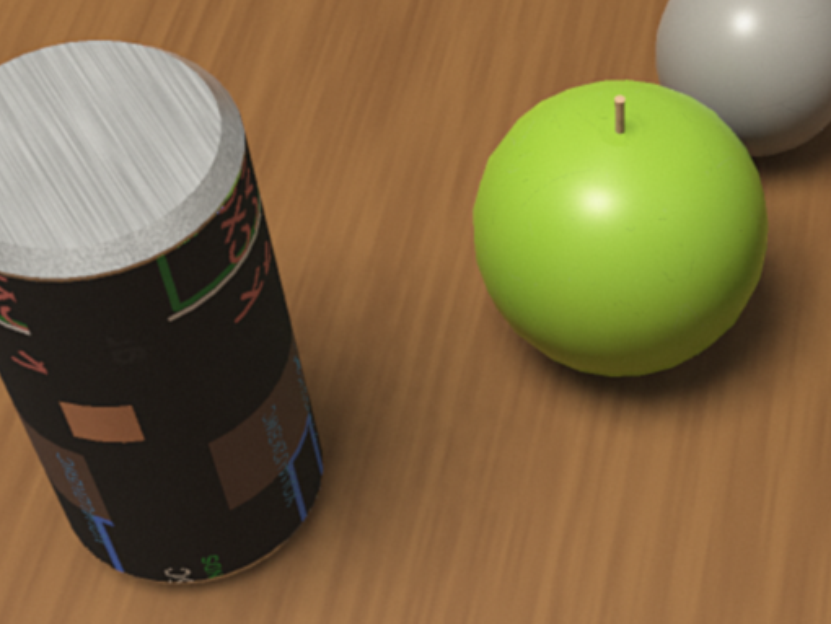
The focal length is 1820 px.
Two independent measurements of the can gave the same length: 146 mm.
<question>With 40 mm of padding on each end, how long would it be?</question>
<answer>226 mm</answer>
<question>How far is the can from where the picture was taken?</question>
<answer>about 405 mm</answer>
